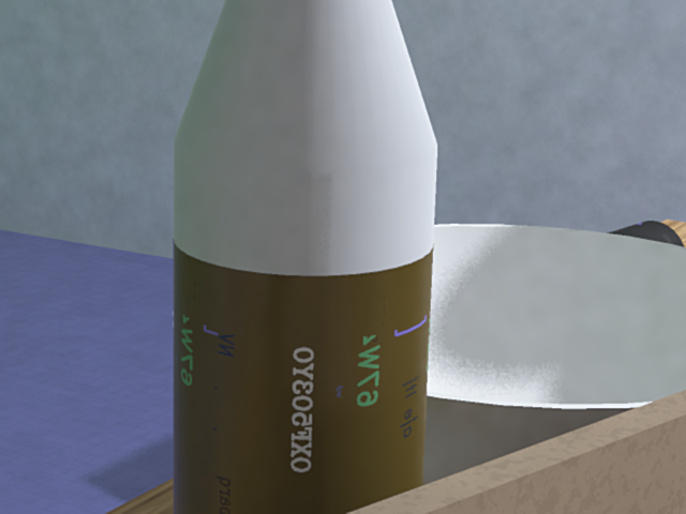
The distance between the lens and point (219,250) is 36.9 centimetres.
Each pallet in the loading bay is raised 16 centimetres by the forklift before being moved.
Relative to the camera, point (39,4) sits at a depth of 355.1 centimetres.
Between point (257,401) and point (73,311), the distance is 286.1 centimetres.
